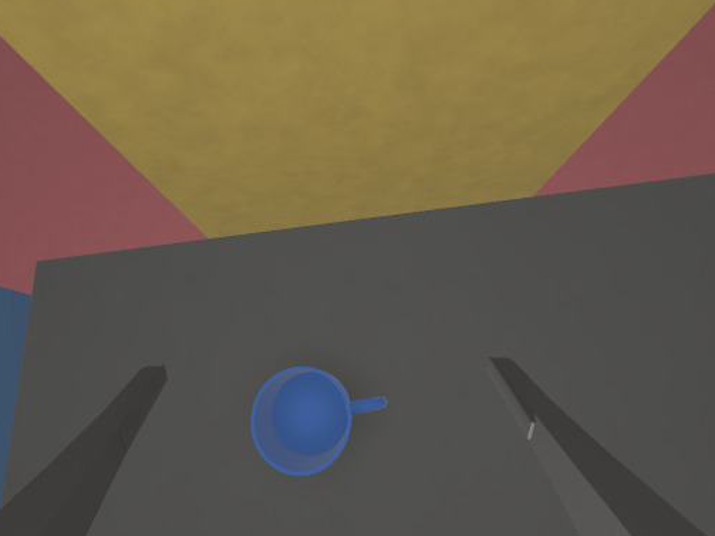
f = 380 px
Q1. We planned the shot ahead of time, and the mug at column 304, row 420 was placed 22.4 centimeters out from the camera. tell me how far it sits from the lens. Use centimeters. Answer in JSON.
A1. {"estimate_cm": 22.4}

